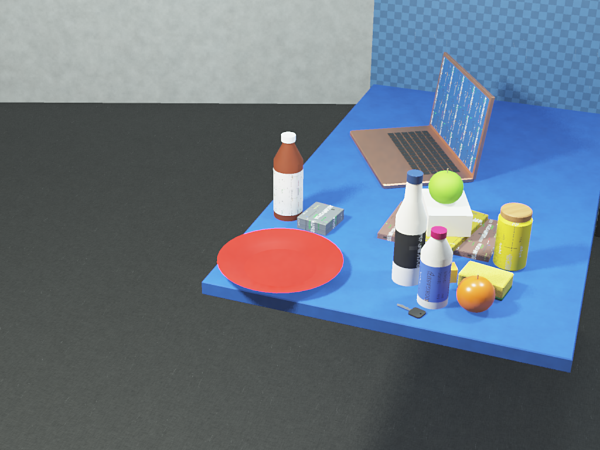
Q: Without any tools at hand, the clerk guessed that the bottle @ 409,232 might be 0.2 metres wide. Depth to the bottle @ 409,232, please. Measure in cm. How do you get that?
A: Physical size ≈ 5.8 cm
Endpoints: (395, 226), (426, 229)
Apparent size = √((426 − 395)² + (229 − 226)²) = 31 px
Focal length ≈ 910 px
Depth = focal length × physical size ÷ apparent size = 910 × 5.8 ÷ 31 = 170.3 cm
